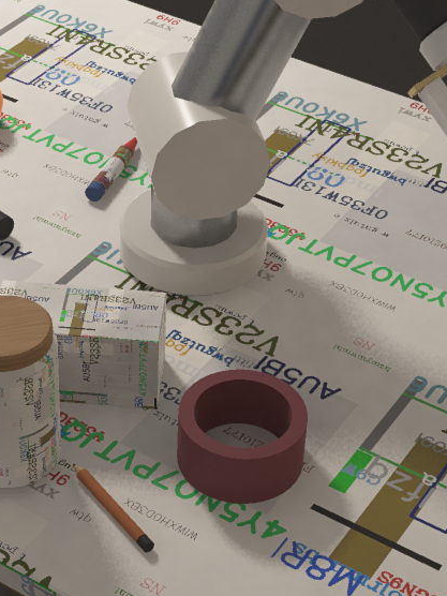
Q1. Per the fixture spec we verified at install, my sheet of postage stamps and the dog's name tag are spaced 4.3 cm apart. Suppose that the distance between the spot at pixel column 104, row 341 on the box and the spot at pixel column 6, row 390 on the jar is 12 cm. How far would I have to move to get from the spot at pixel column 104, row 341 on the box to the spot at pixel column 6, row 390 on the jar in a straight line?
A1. 12 cm.

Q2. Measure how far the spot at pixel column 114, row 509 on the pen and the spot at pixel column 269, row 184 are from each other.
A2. 44.5 cm.

